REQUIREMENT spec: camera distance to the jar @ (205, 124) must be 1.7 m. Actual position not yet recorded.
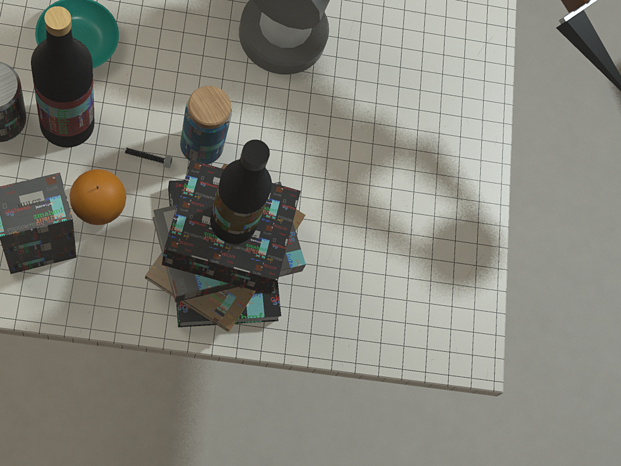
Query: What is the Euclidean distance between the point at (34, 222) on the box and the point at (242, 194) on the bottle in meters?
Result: The distance is about 0.3 m.
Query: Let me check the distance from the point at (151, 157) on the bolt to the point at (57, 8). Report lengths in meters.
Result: Somewhere around 0.3 m.
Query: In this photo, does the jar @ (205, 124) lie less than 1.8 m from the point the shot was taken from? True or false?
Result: true
